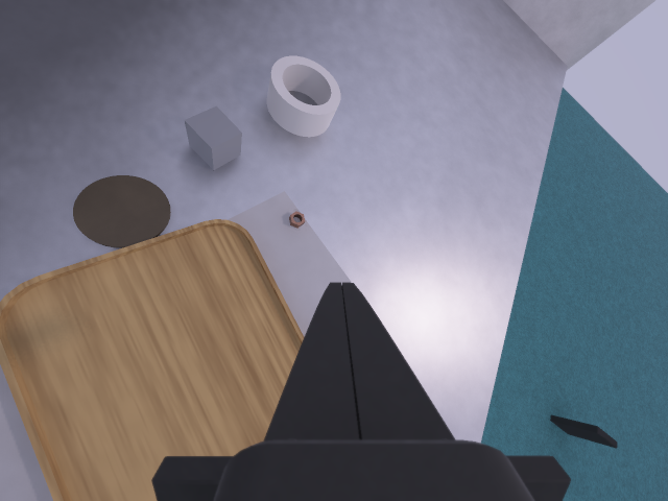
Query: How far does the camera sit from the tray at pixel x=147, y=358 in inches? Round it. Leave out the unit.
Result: 10
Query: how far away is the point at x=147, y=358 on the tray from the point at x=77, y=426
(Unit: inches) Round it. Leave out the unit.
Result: 3
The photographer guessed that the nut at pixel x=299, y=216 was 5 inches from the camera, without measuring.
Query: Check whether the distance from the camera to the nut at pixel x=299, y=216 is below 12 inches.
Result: no
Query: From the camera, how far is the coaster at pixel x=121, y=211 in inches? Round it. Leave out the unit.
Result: 11
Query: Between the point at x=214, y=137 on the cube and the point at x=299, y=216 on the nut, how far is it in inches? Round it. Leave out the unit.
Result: 6
